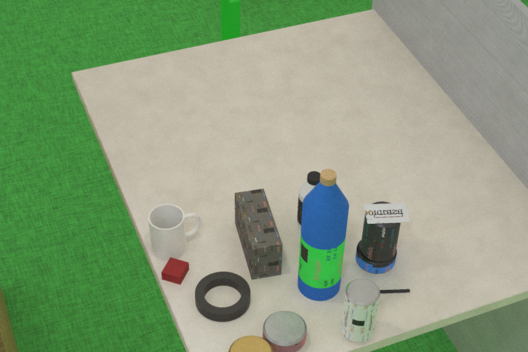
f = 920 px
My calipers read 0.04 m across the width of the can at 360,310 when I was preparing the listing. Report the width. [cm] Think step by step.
Physical size = 4.0 cm, as given
No estimate is needed, so the answer is 4.0 cm.
